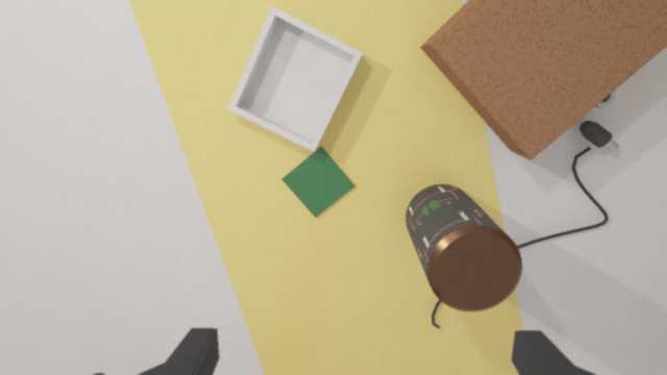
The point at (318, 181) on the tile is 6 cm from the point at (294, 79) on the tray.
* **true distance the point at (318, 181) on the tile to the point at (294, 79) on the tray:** 6 cm
